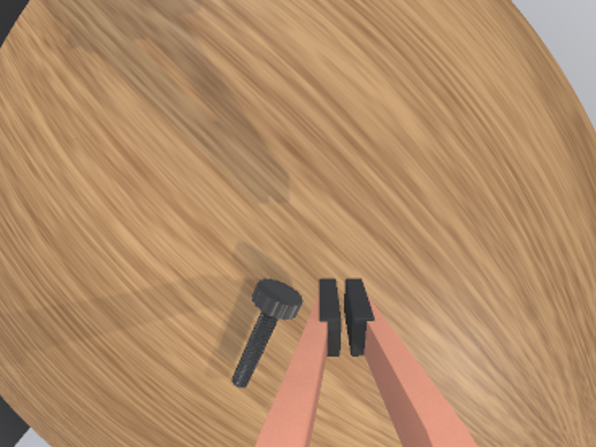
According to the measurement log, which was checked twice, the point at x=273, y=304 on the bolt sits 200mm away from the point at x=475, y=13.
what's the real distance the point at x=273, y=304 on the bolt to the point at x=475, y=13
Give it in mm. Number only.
200
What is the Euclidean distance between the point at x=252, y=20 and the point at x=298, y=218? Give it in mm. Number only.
111
